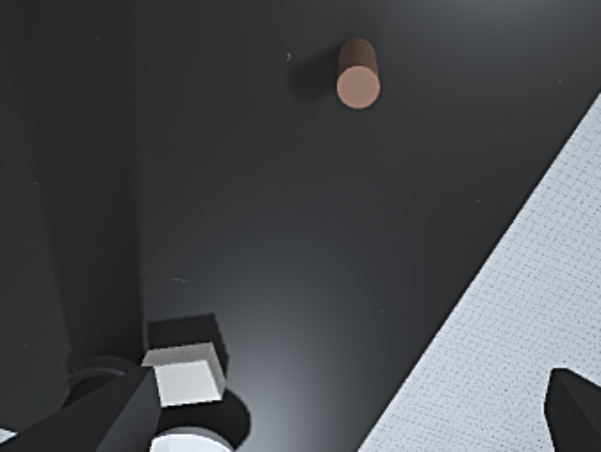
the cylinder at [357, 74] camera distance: 38 cm.
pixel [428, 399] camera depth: 188 cm.
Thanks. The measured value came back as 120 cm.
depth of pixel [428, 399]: 120 cm.
